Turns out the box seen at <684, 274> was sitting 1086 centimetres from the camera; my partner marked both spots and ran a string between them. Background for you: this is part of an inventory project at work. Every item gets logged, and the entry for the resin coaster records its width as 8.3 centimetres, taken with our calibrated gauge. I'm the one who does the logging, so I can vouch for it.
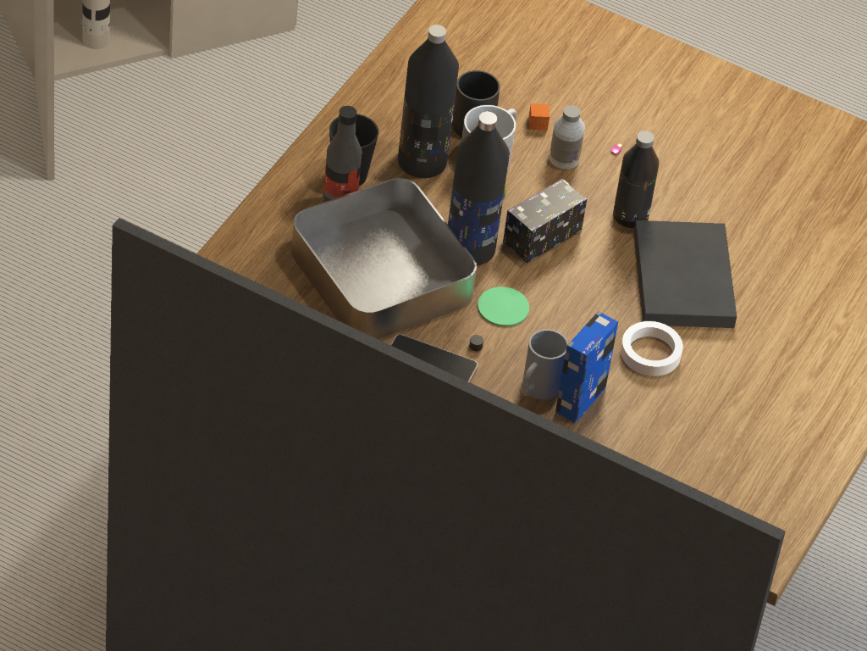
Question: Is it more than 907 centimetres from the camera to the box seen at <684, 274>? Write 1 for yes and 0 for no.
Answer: 1

